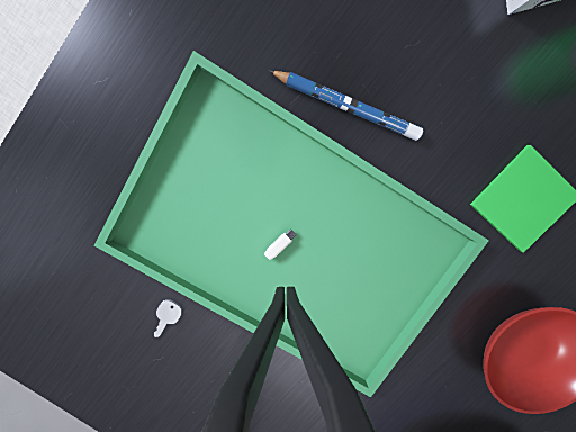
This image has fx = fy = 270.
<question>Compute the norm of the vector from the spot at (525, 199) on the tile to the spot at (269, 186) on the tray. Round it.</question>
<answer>About 0.25m.</answer>
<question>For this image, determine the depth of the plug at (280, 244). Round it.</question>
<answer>About 0.26m.</answer>
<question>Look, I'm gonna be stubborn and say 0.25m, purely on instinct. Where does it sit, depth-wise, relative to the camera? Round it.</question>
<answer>About 0.26m.</answer>
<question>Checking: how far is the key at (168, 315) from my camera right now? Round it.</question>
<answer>About 0.28m.</answer>
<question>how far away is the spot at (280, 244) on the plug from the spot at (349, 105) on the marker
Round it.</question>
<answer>About 0.14m.</answer>
